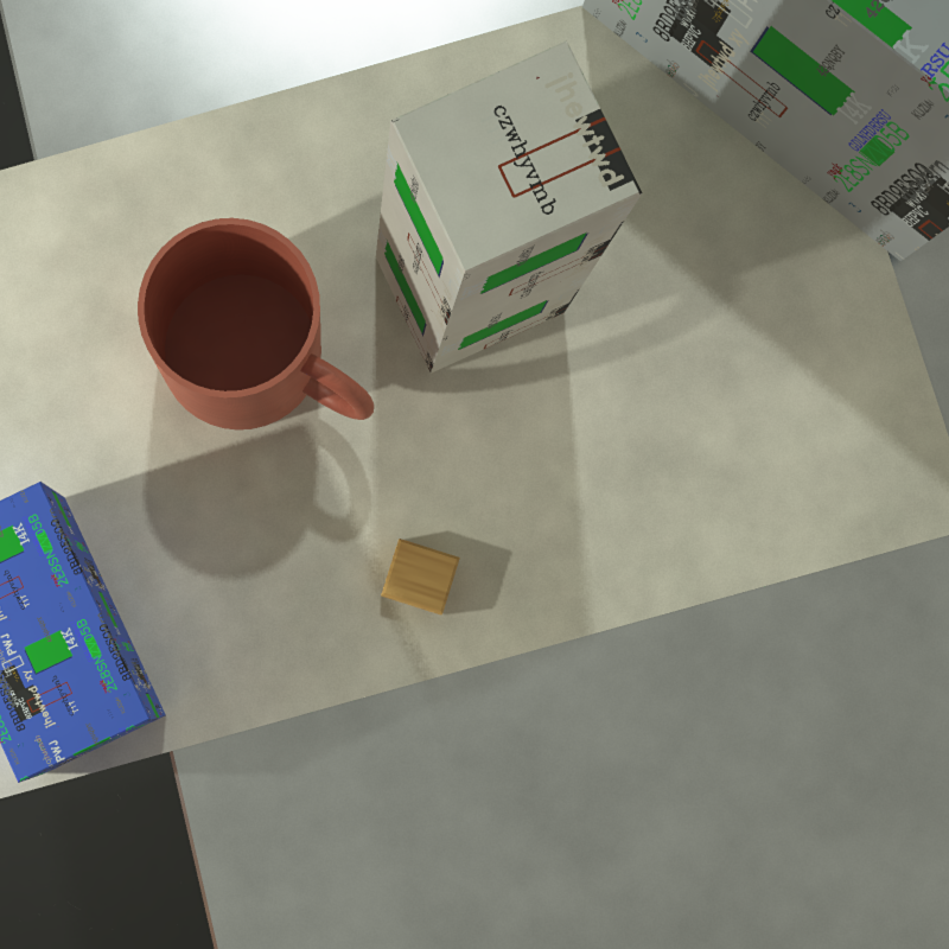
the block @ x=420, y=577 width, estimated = 0.031 metres
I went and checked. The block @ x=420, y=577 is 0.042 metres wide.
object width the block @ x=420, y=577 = 0.042 metres
